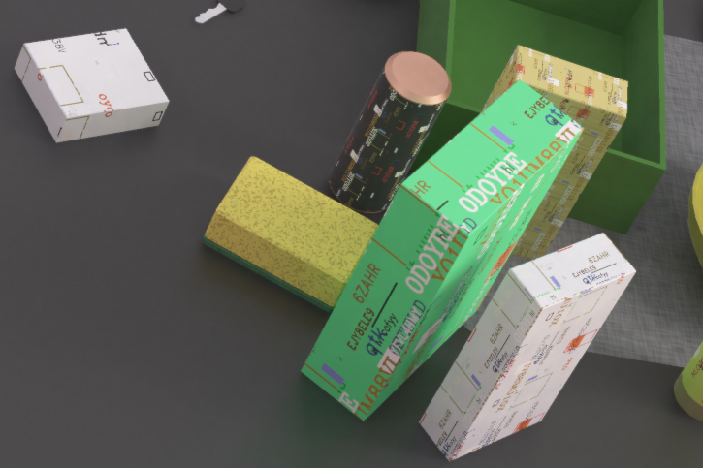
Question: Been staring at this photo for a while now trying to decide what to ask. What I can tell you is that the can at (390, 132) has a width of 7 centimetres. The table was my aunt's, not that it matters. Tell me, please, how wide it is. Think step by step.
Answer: Physical span = 7.0 cm (given)
No estimate is needed, so the answer is 7.0 cm.
